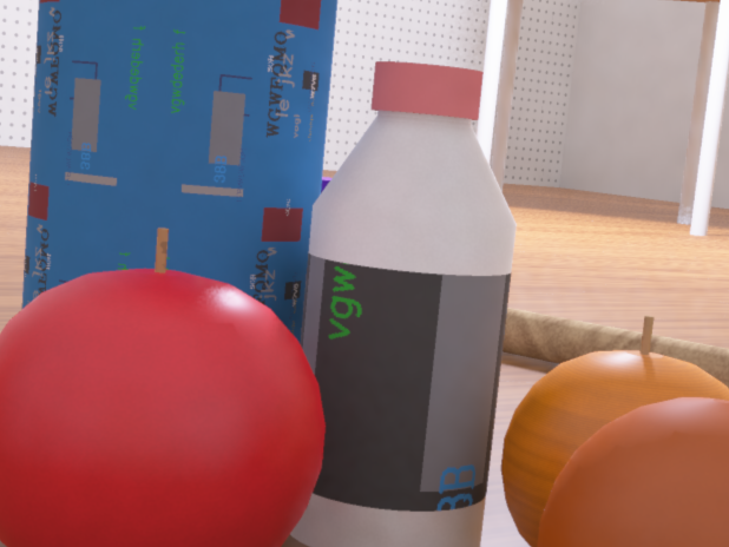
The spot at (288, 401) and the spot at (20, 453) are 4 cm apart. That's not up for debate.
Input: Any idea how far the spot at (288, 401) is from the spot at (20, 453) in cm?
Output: 4
